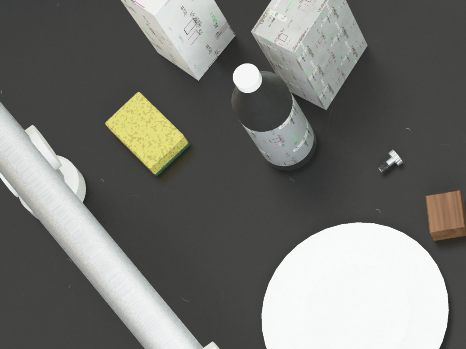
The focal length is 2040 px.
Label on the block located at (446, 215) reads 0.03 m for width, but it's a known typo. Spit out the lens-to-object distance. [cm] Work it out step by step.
Actual size ≈ 4.3 cm
Edges: (427, 217), (465, 213)
Size in pixels = √((465 − 427)² + (217 − 213)²) = 38 px
Distance from the camera = focal length × actual size / size in pixels = 2040 × 4.3 / 38 = 230.8 cm
